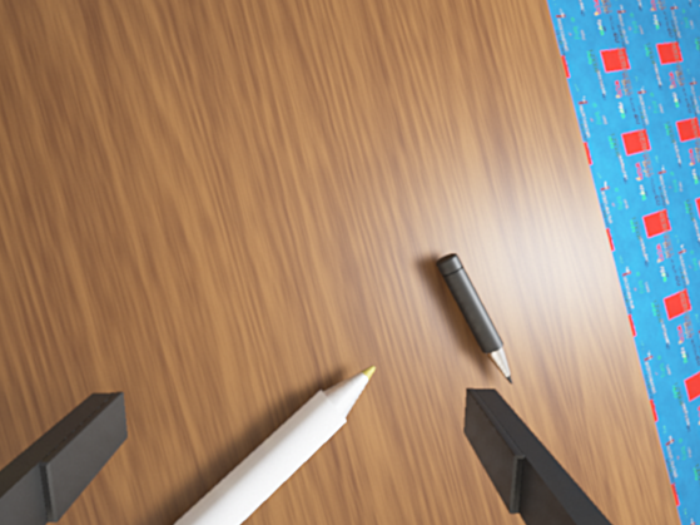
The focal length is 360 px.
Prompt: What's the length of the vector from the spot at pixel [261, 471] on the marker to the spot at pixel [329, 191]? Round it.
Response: It comes to 5 inches.

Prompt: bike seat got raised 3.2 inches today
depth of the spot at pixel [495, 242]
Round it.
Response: The depth is 9 inches.

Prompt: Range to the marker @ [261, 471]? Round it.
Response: Close to 6 inches.

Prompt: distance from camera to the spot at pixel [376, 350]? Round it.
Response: It's 8 inches away.

